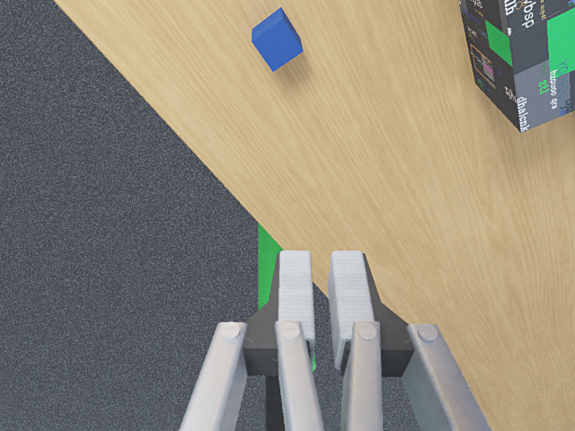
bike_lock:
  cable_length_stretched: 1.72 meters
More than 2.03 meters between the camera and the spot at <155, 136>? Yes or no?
No
